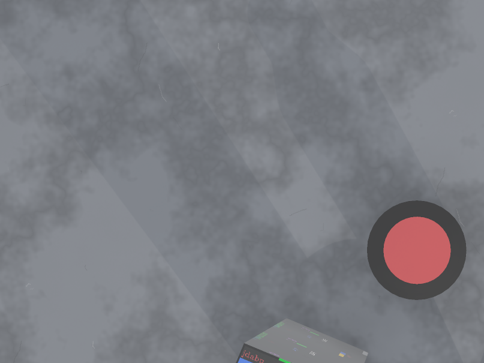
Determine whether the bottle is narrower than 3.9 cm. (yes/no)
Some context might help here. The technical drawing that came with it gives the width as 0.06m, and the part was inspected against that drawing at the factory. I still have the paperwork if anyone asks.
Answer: No
